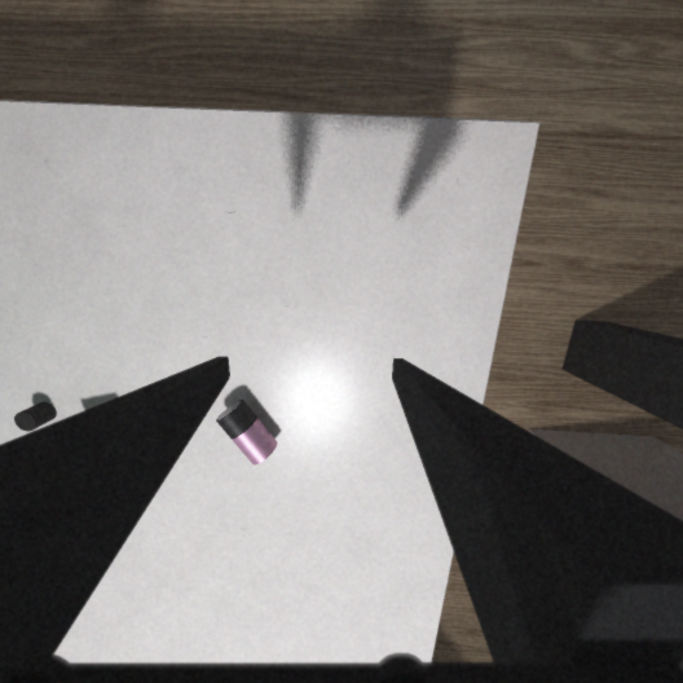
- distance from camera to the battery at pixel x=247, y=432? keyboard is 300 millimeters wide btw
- about 289 millimeters
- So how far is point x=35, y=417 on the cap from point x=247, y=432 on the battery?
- about 228 millimeters
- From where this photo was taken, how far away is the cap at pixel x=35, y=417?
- about 298 millimeters
